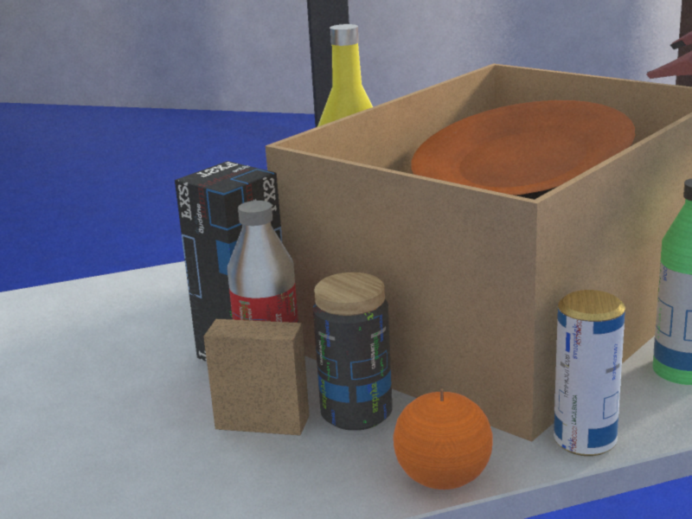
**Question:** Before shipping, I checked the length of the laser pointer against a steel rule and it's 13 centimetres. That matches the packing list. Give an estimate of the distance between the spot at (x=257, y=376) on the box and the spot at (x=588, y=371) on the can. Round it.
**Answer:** 28 centimetres

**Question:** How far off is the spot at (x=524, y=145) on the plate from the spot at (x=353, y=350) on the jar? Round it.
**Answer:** 36 centimetres

